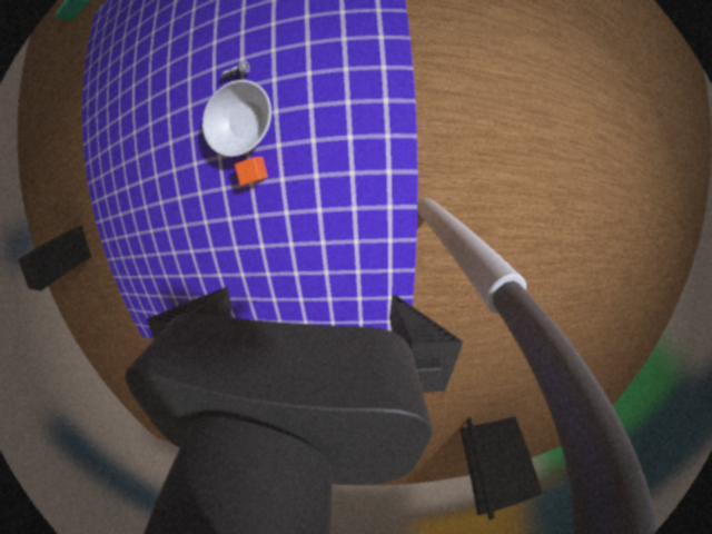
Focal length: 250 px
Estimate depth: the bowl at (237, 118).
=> 0.307m.
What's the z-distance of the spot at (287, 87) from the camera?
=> 0.291m.
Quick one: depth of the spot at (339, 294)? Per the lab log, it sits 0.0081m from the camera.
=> 0.0081m can't be right. It looks like about 0.439m.
